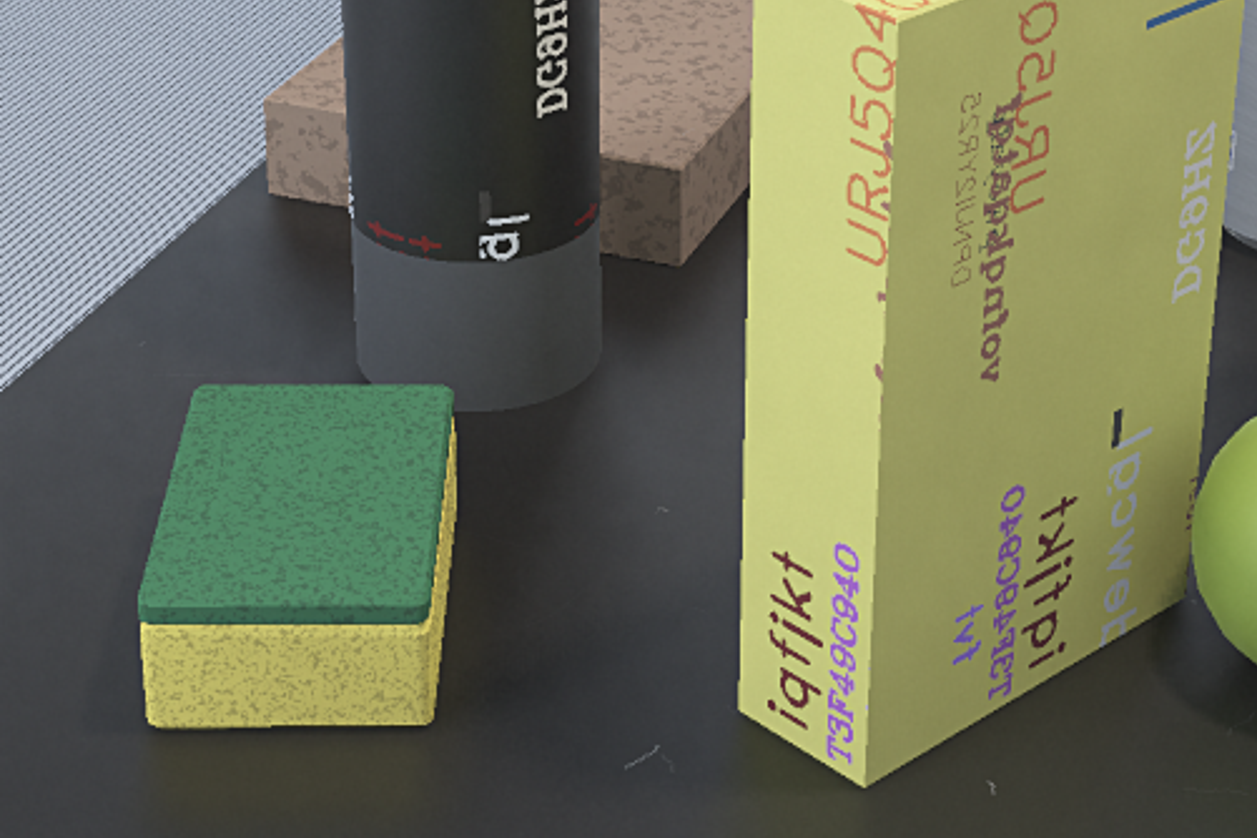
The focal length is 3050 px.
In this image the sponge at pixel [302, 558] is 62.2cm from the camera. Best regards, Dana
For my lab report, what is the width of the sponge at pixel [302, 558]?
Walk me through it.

Depth: about 62.2 cm (given)
Edges: (149, 555), (450, 555)
Size in the image = 450 - 149 = 301 px
True size = depth * size in the image / focal length = 62.2 * 301 / 3050 = 6.1 cm
